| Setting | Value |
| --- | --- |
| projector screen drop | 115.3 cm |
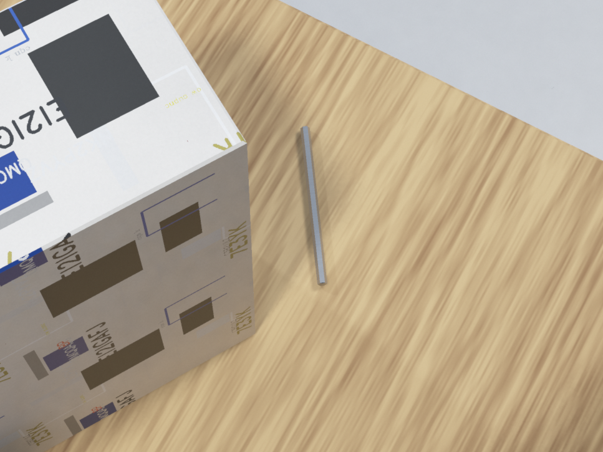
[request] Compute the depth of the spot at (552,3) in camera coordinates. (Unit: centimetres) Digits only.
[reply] 162.4
